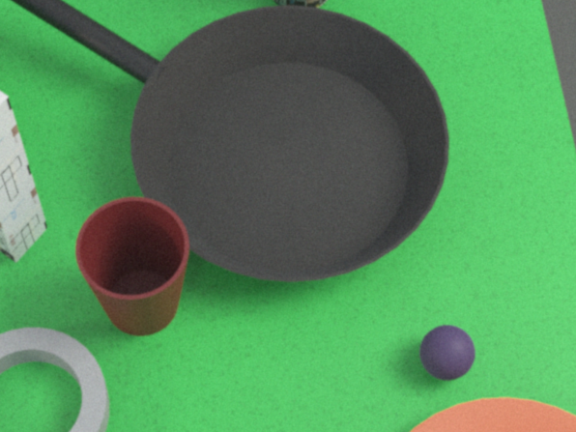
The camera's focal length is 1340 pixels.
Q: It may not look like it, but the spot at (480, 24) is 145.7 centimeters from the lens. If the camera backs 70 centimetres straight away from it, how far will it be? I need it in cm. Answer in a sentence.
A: That comes to 215.7 centimetres.
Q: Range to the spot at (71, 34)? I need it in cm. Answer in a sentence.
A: Seen from the camera, the spot at (71, 34) lies at a depth of 135.9 centimetres.
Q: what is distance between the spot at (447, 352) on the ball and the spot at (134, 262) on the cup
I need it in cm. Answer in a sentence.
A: Going straight from the spot at (447, 352) on the ball to the spot at (134, 262) on the cup covers 31.3 centimetres.
